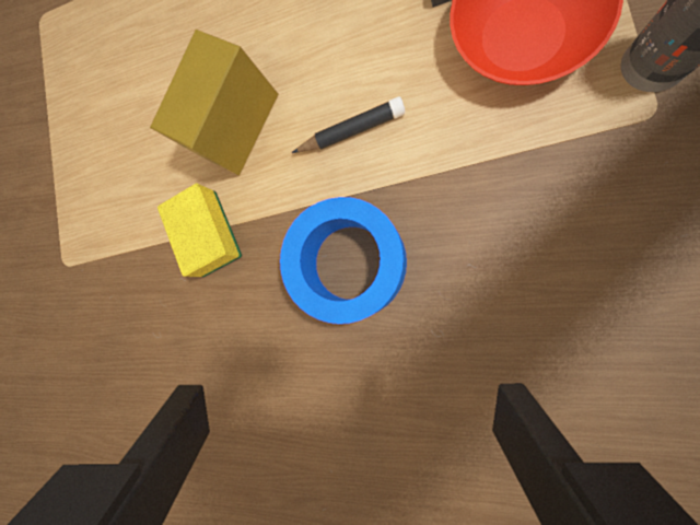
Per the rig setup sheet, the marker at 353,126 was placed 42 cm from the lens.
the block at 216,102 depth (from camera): 38 cm
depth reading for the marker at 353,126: 42 cm
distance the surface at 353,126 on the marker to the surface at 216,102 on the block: 16 cm
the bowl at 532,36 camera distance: 39 cm
